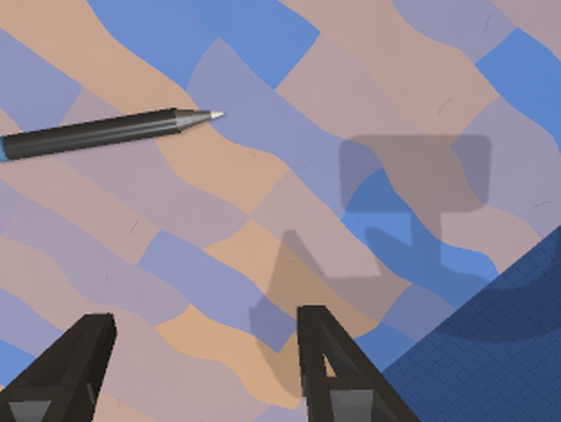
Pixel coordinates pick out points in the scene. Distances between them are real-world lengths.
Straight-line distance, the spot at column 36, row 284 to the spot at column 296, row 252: 0.153 metres.
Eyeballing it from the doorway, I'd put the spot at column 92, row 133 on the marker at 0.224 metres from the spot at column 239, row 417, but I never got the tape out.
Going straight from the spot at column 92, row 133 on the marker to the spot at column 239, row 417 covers 0.212 metres.
